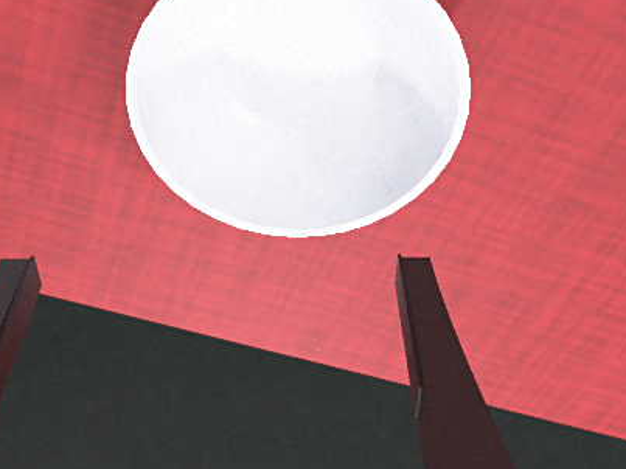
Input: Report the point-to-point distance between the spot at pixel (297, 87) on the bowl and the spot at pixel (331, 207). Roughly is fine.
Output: My estimate is 4 cm.
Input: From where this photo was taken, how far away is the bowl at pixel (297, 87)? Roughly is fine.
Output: It's about 26 cm away.
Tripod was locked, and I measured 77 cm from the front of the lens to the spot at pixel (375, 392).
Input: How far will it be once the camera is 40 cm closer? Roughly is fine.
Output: It works out to 37 cm.
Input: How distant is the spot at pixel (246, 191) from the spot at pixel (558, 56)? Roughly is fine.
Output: 11 cm
